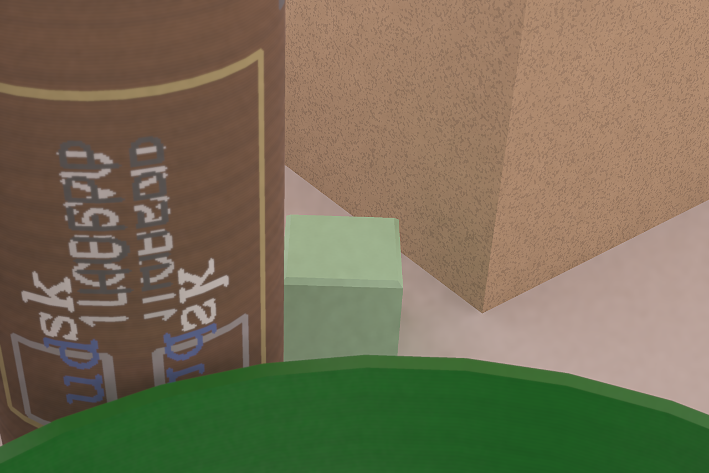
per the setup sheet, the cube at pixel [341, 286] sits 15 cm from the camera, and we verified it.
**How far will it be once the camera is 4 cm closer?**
That comes to 11 cm.

